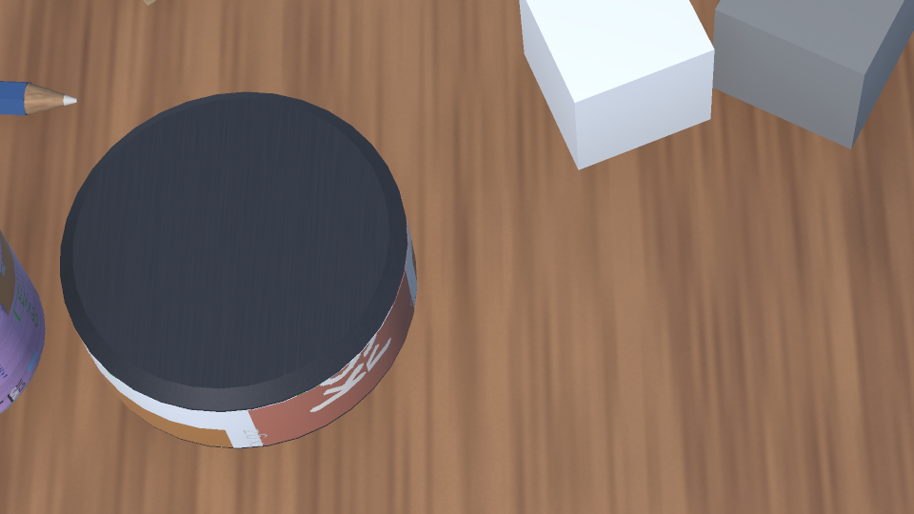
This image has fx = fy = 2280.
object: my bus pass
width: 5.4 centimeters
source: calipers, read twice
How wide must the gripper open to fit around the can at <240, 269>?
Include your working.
Depth ~ 55.0 cm
Opposite edges: (68, 313), (408, 228)
Span in pixels = sqrt((408 - 68)**2 + (313 - 228)**2) = 350 px
True span = depth * span in pixels / focal length = 55.0 * 350 / 2280 = 8.4 cm
